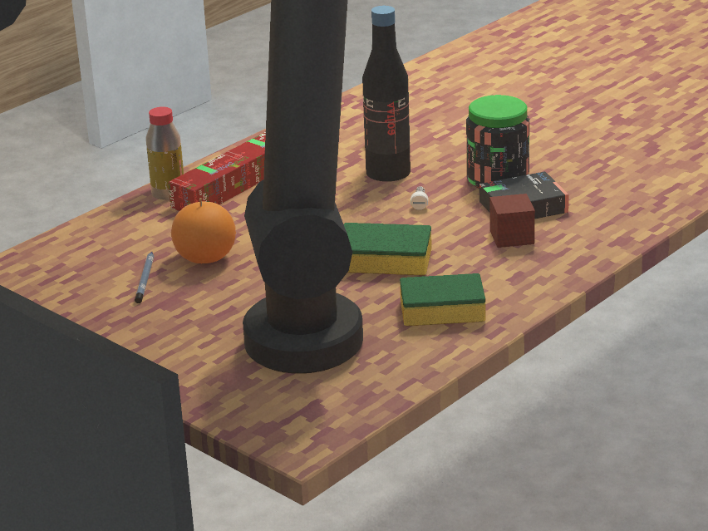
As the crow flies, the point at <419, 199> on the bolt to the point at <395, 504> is 1.03 meters.
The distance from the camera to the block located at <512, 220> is 2.12 meters.
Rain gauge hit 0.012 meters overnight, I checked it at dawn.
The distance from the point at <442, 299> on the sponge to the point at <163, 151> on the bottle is 0.48 meters.
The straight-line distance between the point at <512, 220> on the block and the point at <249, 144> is 0.41 meters.
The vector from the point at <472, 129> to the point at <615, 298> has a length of 1.55 meters.
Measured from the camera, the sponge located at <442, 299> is 1.97 meters away.
